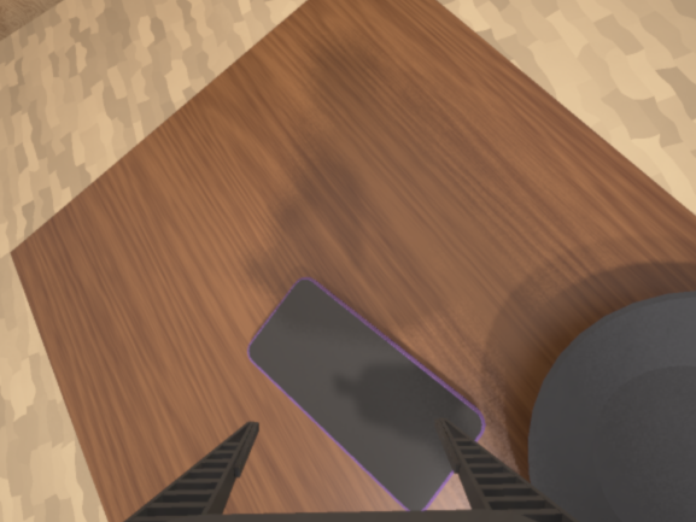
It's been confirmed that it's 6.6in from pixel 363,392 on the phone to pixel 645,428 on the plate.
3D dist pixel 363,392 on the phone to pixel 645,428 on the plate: 6.6in
